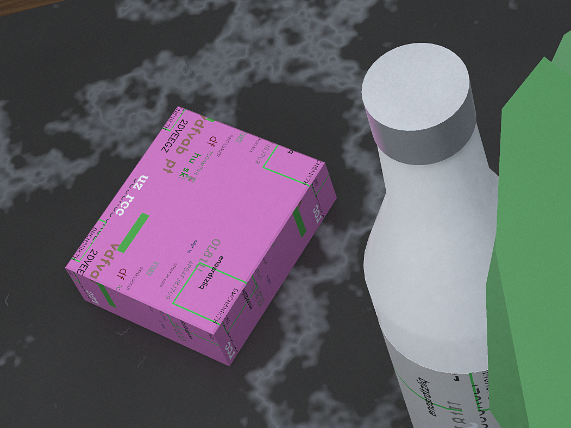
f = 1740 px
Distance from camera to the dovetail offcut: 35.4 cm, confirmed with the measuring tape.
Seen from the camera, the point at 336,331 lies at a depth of 71.2 cm.
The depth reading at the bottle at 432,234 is 51.7 cm.
